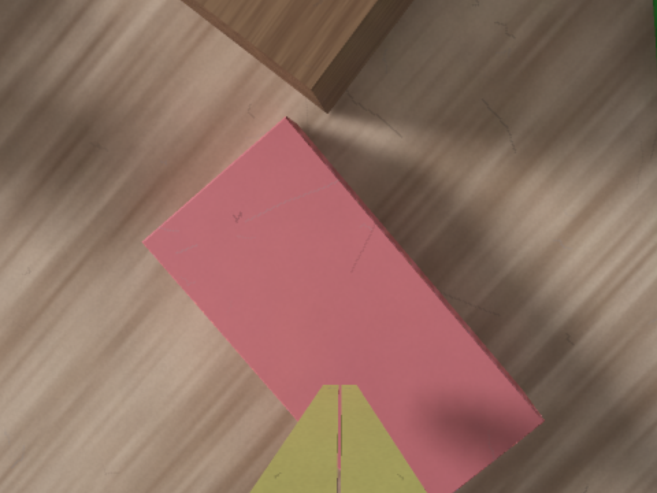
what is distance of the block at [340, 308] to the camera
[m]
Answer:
0.142 m
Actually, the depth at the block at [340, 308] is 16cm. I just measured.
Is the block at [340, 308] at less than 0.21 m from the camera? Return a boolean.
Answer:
true
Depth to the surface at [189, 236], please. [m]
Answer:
0.16 m
